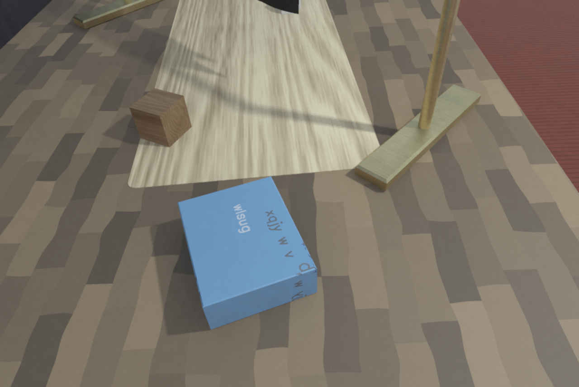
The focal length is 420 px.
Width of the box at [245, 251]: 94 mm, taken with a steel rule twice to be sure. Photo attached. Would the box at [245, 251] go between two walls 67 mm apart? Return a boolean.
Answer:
false
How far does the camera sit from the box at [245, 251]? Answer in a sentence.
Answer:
It's 353 mm away.
